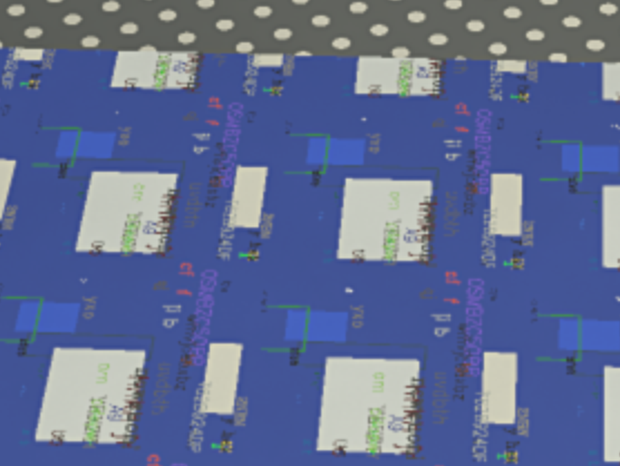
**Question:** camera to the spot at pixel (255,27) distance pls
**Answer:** 69 centimetres

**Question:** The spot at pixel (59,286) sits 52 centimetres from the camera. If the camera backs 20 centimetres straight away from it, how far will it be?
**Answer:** 72 centimetres

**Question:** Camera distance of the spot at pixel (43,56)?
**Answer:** 58 centimetres

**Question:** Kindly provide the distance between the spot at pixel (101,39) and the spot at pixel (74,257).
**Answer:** 17 centimetres

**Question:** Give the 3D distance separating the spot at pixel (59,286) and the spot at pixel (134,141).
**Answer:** 5 centimetres

